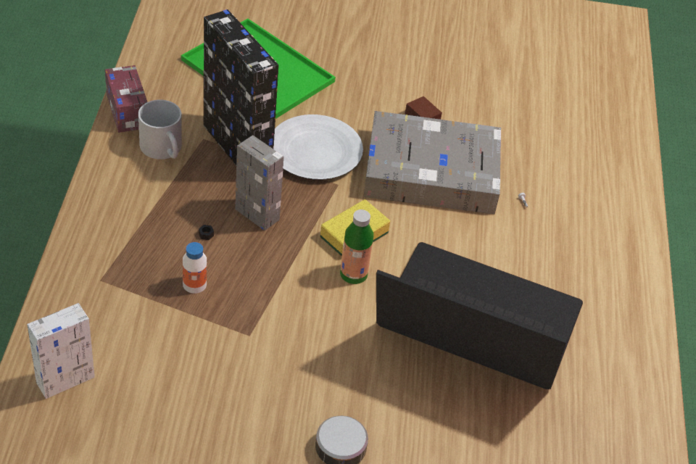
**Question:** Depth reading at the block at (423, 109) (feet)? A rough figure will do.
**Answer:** 9 feet.

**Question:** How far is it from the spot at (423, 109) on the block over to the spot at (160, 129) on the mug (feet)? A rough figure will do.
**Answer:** 2 feet.

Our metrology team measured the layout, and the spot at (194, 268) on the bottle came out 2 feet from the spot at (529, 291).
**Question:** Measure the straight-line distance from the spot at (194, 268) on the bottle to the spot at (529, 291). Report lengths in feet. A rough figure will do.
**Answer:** 2 feet.

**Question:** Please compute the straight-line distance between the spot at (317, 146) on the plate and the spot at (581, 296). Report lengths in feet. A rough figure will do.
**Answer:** 2 feet.

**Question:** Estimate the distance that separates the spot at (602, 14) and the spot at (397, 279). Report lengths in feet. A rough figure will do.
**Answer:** 4 feet.

